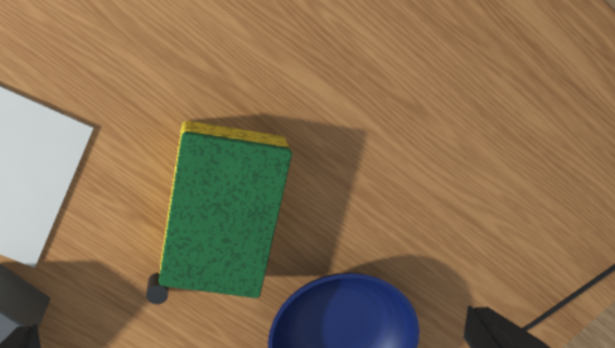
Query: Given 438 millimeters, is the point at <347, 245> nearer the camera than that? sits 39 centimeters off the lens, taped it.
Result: yep
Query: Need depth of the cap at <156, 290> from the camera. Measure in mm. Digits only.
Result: 362
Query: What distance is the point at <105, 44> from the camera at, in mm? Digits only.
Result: 330
